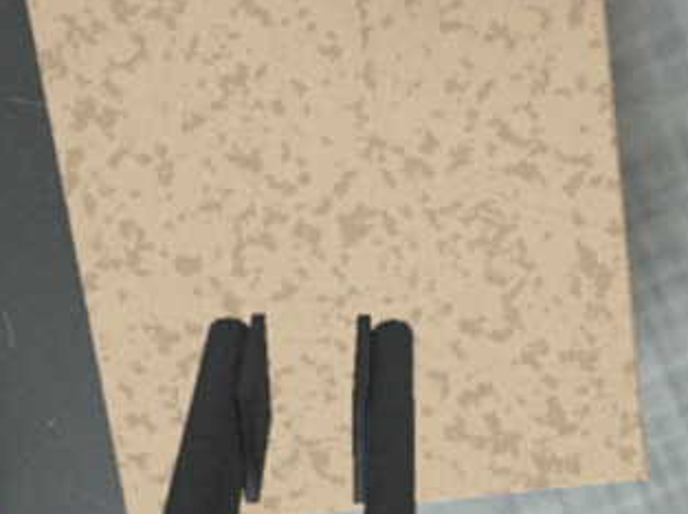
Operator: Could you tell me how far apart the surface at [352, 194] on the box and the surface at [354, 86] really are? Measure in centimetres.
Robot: 2 centimeters
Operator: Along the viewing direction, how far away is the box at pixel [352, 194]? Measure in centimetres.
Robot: 19.5 centimeters
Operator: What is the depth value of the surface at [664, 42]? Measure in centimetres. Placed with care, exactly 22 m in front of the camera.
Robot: It looks closer to 22.2 centimeters, so I'd double-check that 22 m.
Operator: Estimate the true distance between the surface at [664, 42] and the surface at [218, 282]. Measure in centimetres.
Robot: 10.9 centimeters
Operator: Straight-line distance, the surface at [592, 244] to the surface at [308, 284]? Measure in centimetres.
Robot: 5.4 centimeters
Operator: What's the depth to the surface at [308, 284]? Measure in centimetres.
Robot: 20.1 centimeters
